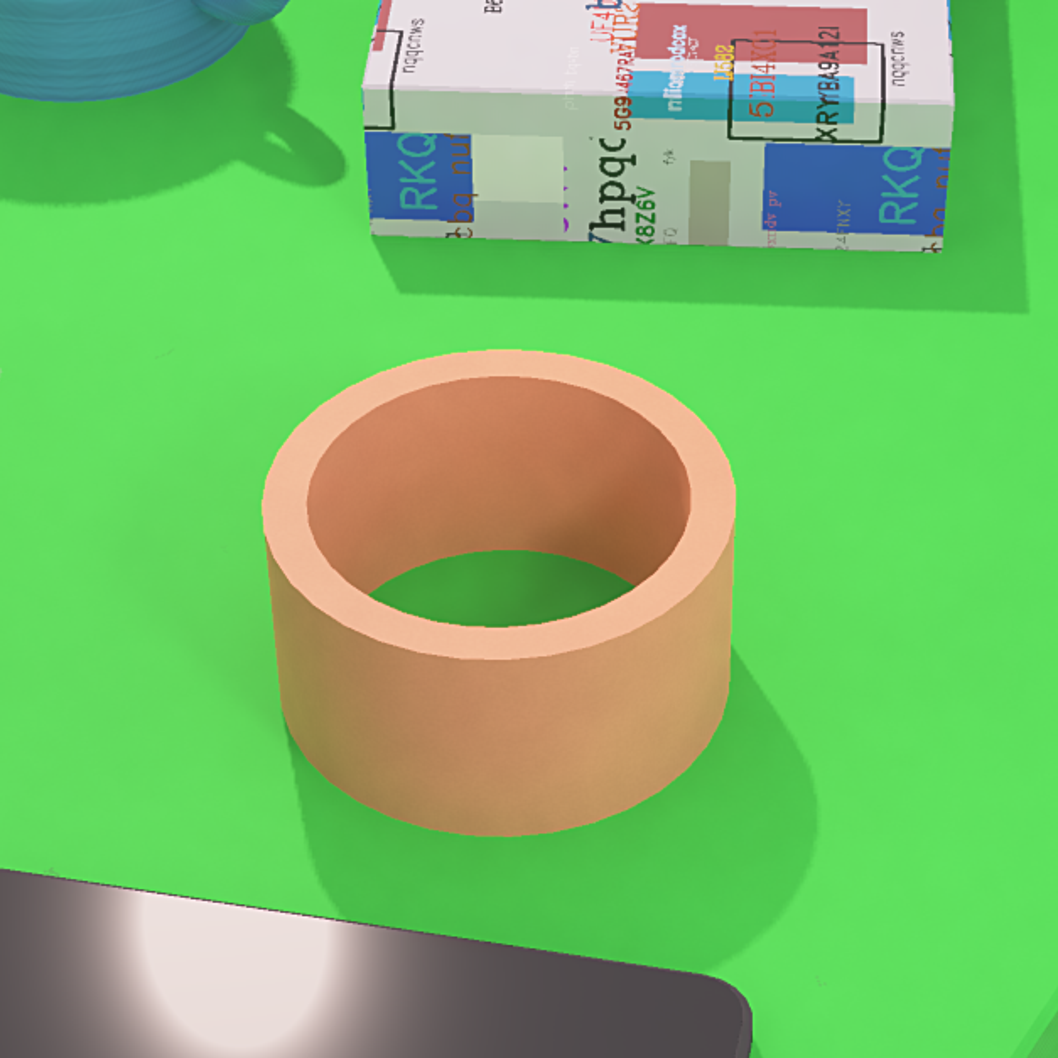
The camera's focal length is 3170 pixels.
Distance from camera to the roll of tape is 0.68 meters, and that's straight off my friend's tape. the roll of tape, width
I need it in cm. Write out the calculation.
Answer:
Distance = 68.0 cm (your figure)
Endpoints: (270, 593), (731, 593)
Apparent size = 731 - 270 = 461 px
True size = distance × apparent size / focal length = 68.0 × 461 / 3170 = 9.9 cm
